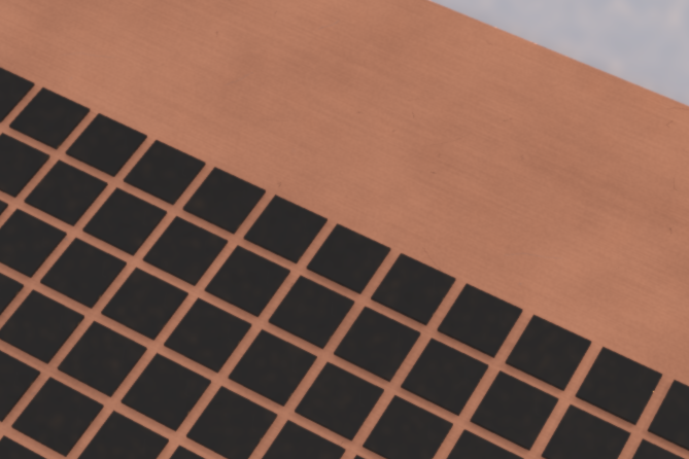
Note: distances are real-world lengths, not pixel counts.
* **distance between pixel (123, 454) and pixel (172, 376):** 1 inch.
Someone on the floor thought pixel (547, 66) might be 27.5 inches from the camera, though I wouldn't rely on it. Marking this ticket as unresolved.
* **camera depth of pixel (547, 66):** 18.7 inches.
